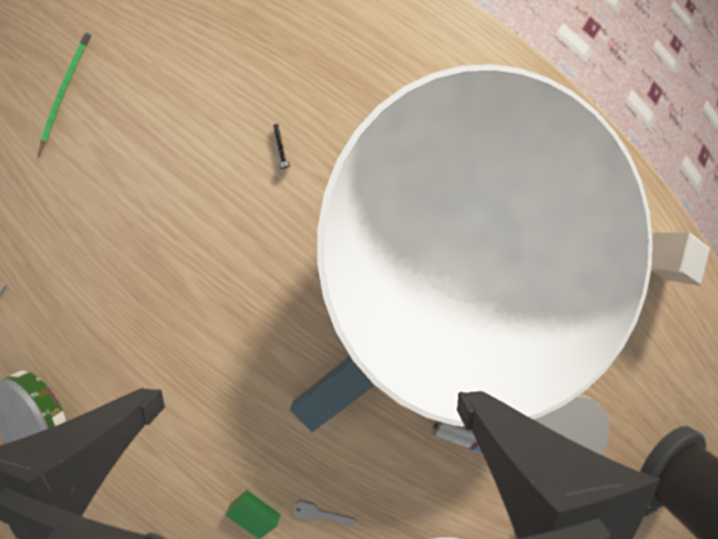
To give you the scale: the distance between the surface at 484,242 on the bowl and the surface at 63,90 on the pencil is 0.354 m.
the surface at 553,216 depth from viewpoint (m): 0.232
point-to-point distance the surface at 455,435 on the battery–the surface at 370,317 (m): 0.113
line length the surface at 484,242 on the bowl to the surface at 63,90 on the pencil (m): 0.354
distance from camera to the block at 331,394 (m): 0.239
